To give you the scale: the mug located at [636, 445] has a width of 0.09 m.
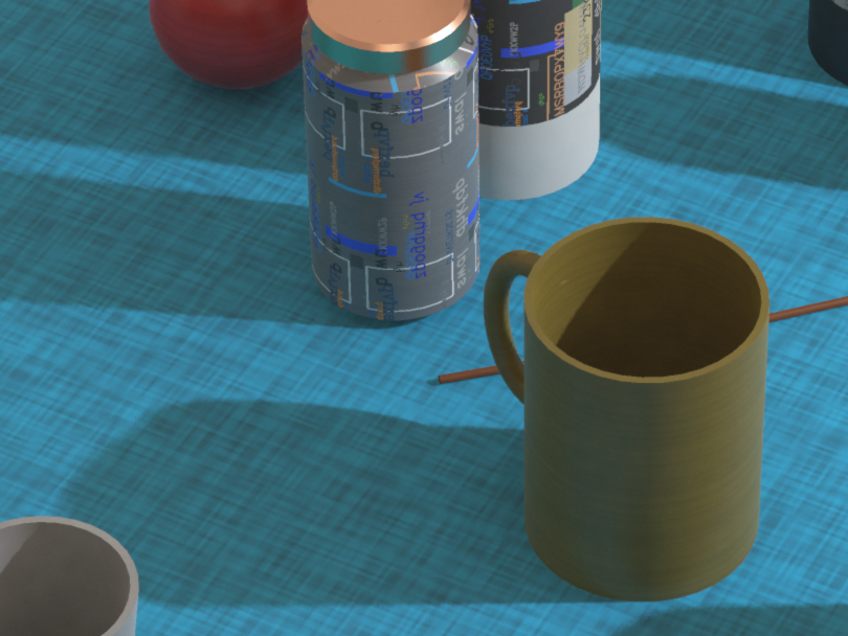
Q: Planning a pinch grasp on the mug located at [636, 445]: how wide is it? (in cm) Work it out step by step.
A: Real span = 9.0 cm, as given
Answer: 9.0 cm
